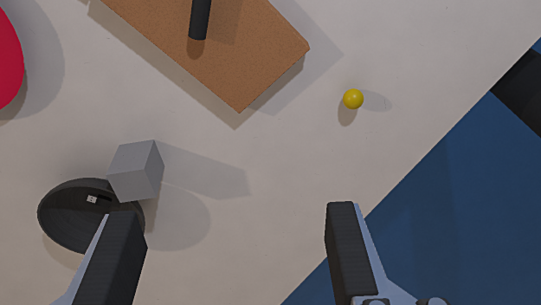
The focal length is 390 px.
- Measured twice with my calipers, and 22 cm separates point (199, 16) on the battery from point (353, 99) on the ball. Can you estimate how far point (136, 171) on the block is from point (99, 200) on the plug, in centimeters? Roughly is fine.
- 15 cm
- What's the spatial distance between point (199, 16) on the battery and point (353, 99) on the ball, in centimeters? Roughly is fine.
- 22 cm
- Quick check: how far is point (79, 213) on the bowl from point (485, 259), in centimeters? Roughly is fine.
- 199 cm
